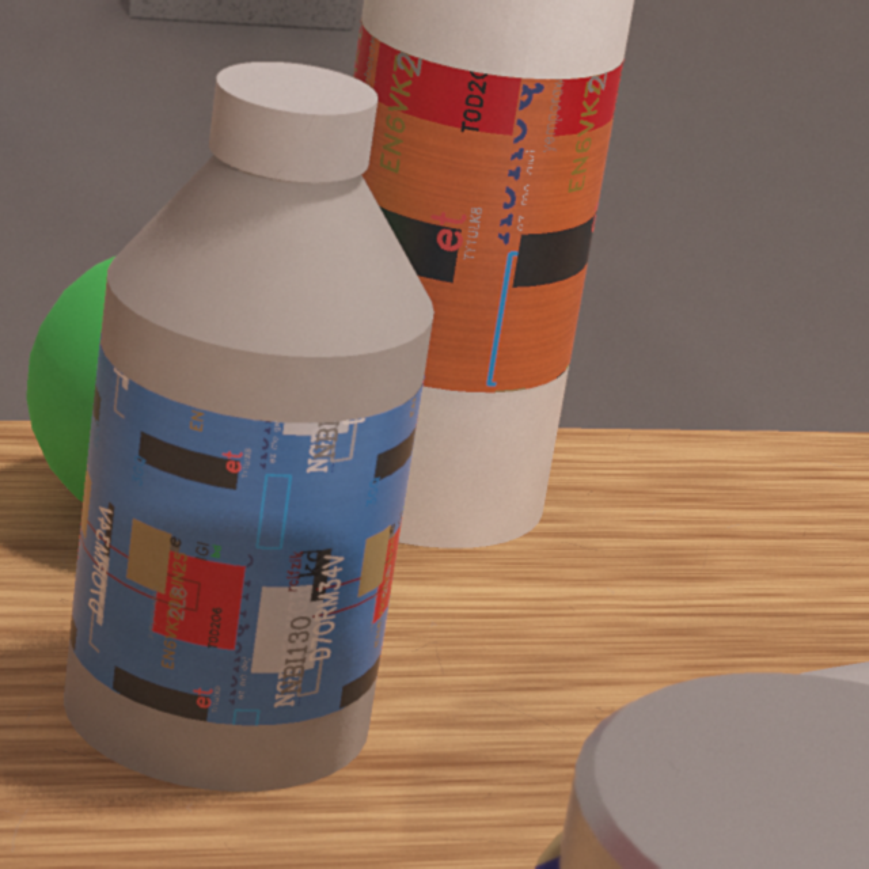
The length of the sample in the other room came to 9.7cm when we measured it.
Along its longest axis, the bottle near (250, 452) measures 14cm.
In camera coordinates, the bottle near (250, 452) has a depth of 51.2cm.
